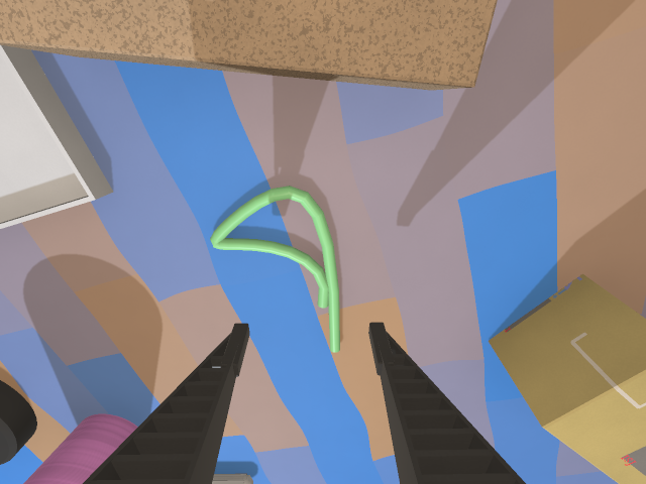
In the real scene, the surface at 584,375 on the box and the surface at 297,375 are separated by 6.2 inches, point to point.
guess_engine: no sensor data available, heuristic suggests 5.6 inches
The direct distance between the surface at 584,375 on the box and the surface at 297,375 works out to 6.2 inches.
